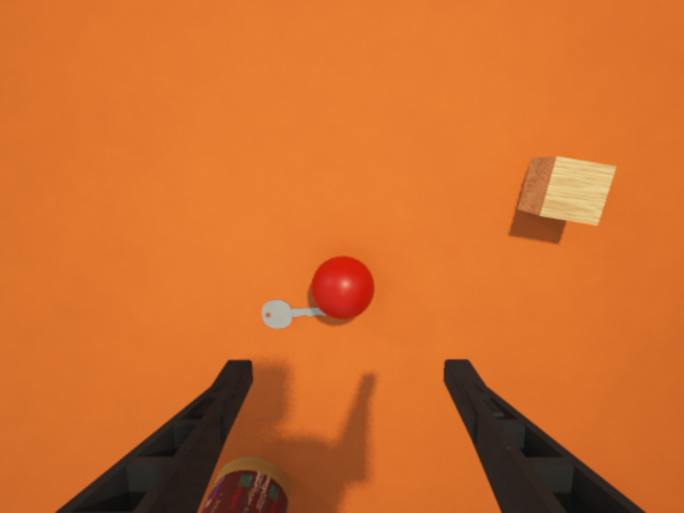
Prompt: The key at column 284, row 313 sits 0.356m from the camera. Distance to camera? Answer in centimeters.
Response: 35.6 centimetres

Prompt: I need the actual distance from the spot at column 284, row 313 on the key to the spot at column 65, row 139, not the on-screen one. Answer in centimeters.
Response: 23.6 centimetres

